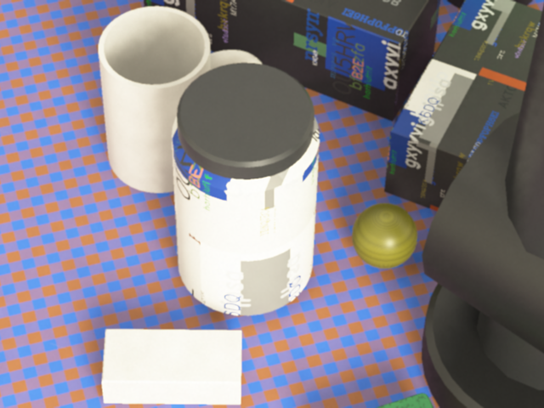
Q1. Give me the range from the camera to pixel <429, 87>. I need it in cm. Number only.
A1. 109.1

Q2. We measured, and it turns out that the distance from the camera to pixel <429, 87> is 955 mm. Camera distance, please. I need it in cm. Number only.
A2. 95.5

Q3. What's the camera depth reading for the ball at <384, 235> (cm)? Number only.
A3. 92.1

